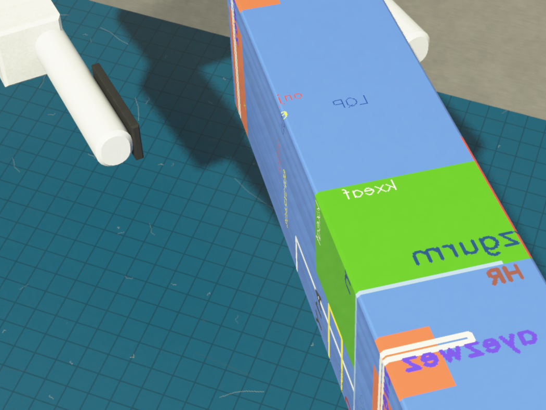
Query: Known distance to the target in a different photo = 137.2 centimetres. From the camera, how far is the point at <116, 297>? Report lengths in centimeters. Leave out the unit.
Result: 54.3
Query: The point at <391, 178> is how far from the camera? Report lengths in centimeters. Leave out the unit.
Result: 27.3
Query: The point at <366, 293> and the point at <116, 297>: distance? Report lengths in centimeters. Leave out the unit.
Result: 31
